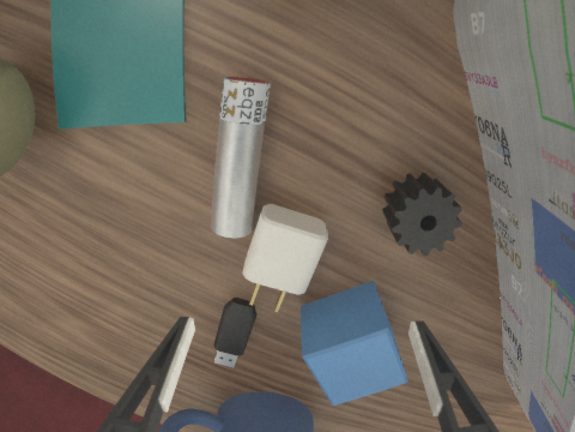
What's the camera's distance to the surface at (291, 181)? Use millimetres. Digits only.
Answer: 171
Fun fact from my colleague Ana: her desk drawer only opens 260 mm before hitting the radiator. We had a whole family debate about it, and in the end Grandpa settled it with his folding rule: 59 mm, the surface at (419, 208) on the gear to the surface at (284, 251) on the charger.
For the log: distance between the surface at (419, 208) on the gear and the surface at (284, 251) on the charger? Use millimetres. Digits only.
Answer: 59
